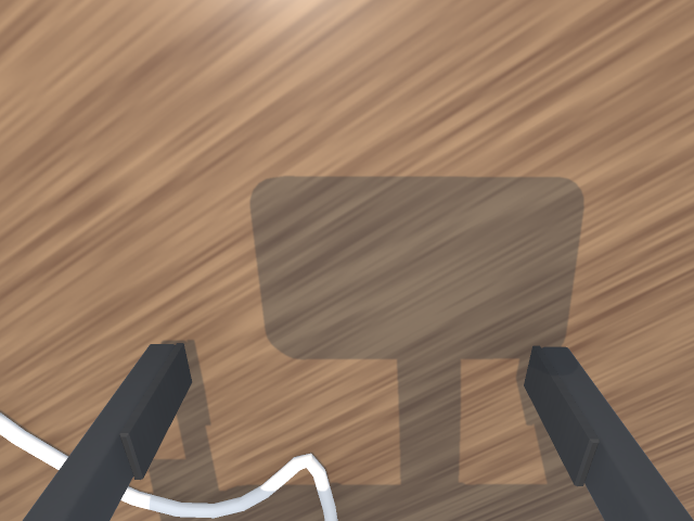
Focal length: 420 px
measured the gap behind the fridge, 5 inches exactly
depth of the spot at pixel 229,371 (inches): 5
